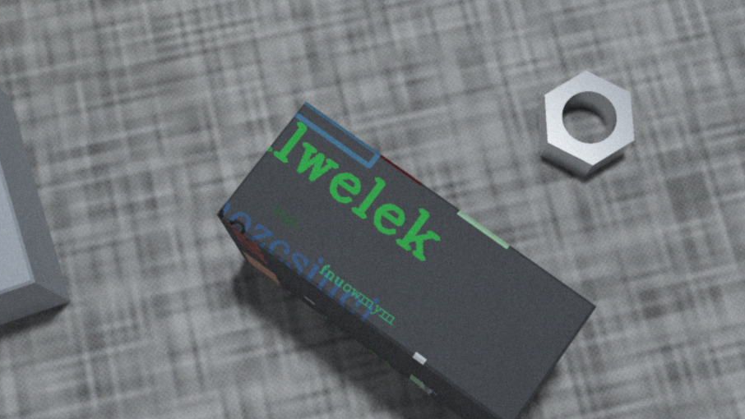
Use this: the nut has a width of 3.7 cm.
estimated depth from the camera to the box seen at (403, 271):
31.7 cm
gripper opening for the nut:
3.7 cm
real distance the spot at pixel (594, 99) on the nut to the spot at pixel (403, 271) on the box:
12.8 cm
